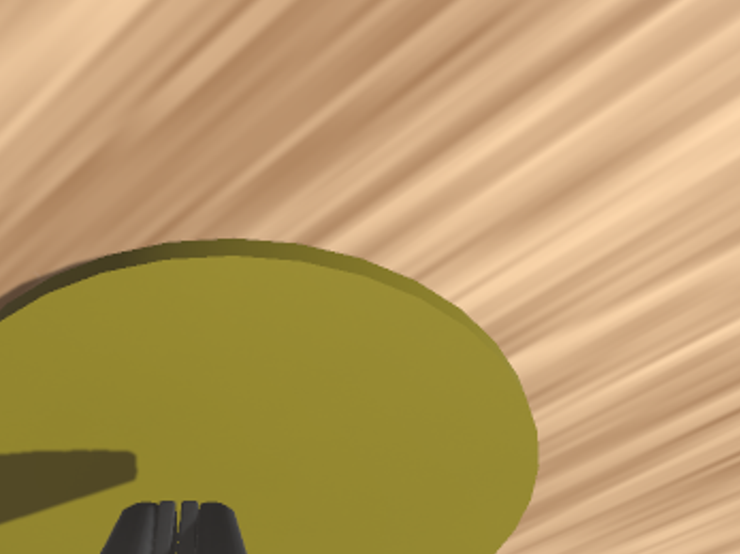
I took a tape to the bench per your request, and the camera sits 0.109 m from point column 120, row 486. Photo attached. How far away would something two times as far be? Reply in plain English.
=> Going by the figure you gave, it's 0.218 m.
